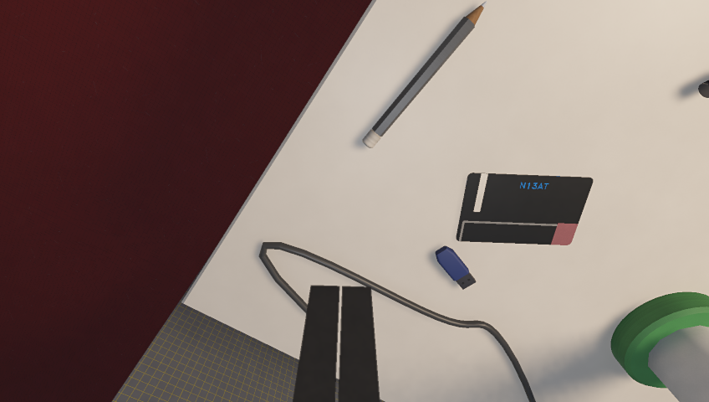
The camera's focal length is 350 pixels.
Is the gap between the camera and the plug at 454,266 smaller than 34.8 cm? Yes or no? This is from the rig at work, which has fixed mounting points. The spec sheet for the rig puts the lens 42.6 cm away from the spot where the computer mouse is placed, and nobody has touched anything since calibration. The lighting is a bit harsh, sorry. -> Yes
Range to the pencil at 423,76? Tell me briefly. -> Somewhere near 20.1 cm.
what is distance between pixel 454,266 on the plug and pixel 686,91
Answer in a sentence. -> I get 17.9 cm.
